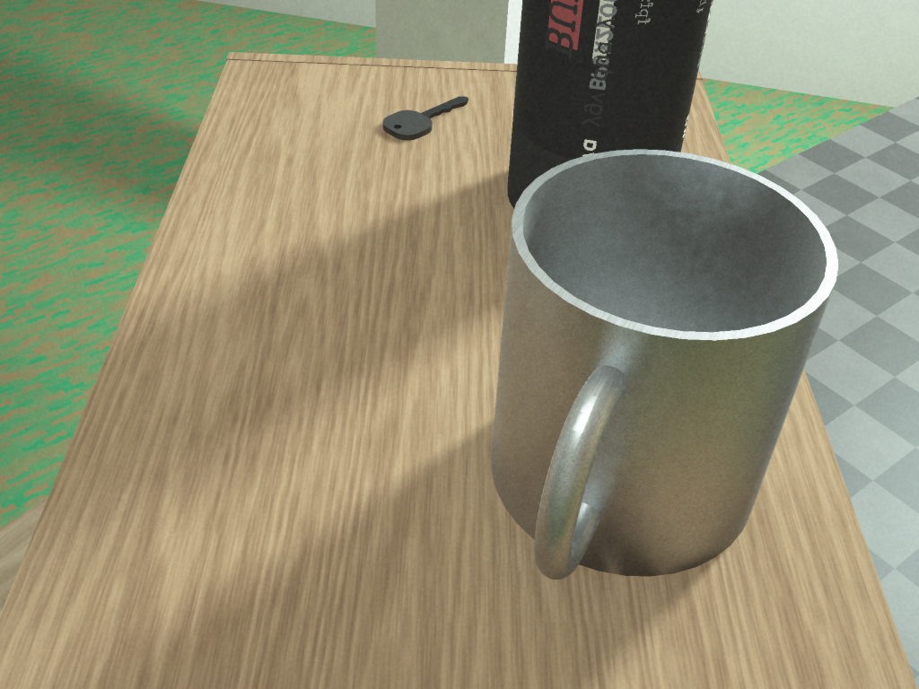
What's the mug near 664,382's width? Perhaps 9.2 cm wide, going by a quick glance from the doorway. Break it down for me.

Depth ≈ 28.7 cm
Edge pixels: (500, 355), (798, 381)
Size in pixels = √((798 - 500)² + (381 - 355)²) = 299 px
Focal length ≈ 1000 px
Actual size = depth · size in pixels / focal length = 28.7 · 299 / 1000 = 8.6 cm
